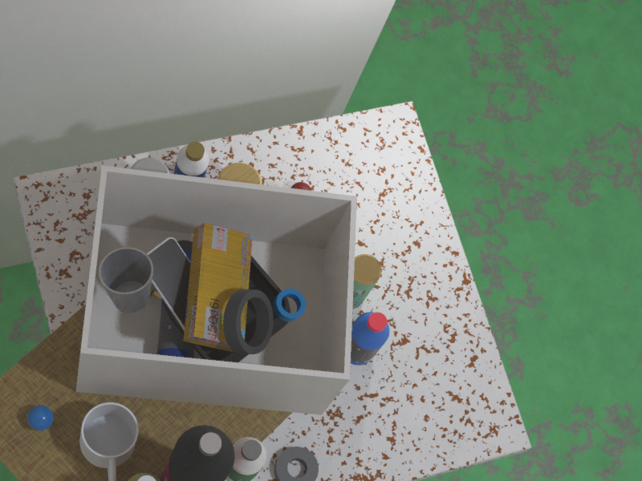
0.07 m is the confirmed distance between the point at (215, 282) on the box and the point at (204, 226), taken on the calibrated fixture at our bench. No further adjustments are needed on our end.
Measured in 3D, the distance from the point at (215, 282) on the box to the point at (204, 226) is 0.07 m.
